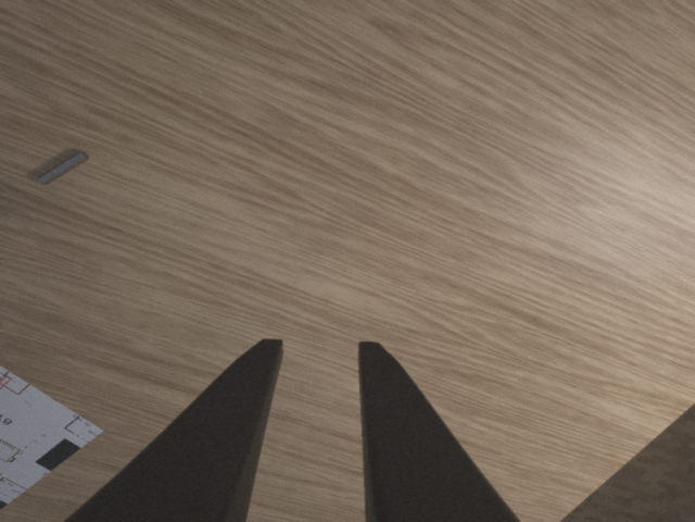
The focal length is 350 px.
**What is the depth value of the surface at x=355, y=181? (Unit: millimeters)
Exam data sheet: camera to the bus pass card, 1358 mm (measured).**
Approximately 214 mm.

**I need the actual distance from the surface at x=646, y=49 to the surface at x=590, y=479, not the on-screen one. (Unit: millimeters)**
Approximately 362 mm.

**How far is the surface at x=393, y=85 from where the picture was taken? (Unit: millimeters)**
I'd say 192 mm.

